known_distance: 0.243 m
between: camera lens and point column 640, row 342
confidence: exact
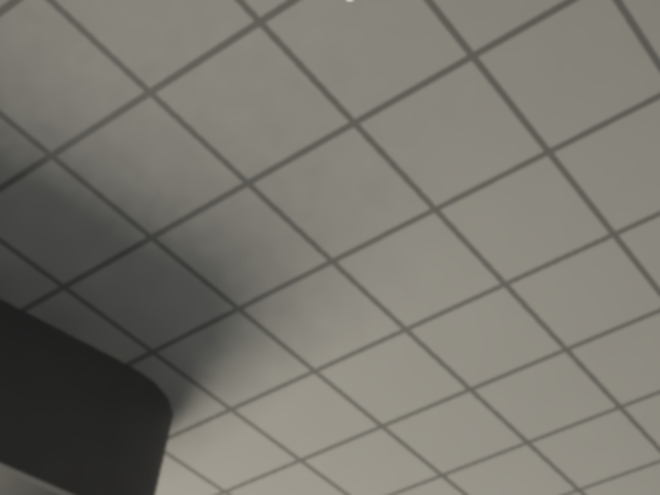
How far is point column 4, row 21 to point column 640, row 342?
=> 0.153 m
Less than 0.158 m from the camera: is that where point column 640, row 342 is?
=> No.
